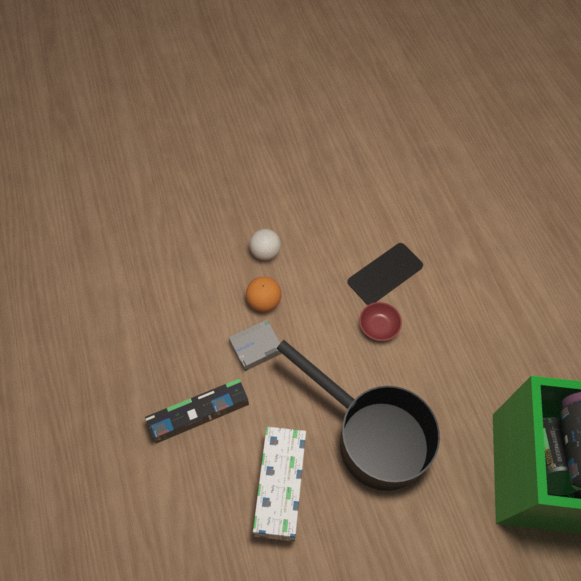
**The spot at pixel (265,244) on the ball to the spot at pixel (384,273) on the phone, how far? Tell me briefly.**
approx 26.1 cm

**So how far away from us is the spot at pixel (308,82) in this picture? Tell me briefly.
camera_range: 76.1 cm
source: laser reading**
That's 76.1 cm.

